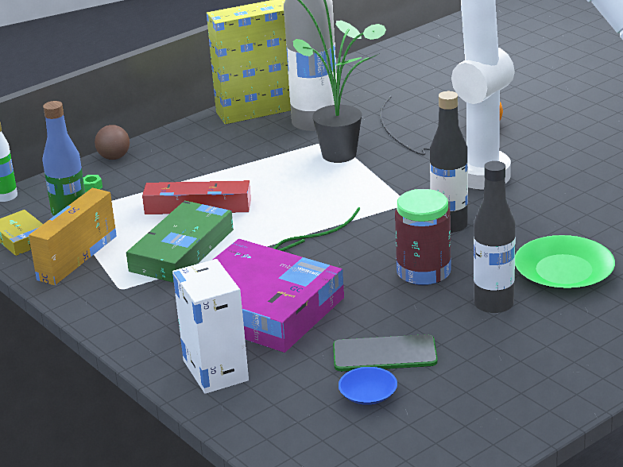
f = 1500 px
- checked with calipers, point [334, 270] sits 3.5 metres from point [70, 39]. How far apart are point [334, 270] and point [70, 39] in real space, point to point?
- I get 3.5 metres.
